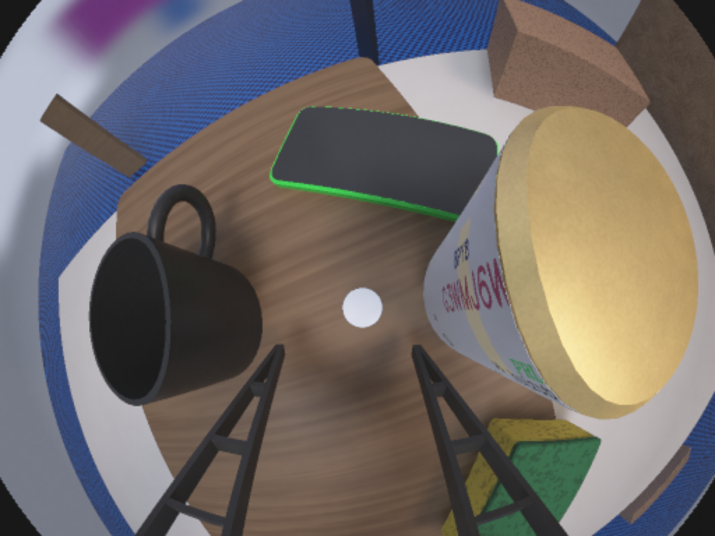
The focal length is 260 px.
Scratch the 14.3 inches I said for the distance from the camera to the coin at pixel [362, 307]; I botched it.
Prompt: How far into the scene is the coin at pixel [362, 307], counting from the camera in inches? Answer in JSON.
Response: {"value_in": 5.6}

